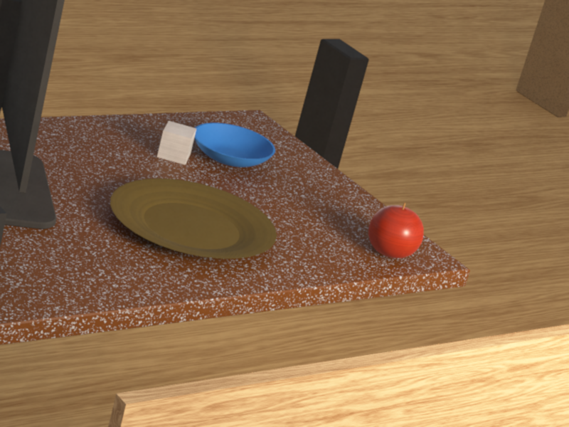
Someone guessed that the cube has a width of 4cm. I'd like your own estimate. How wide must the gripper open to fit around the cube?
5cm
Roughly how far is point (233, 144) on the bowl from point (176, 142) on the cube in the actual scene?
14cm
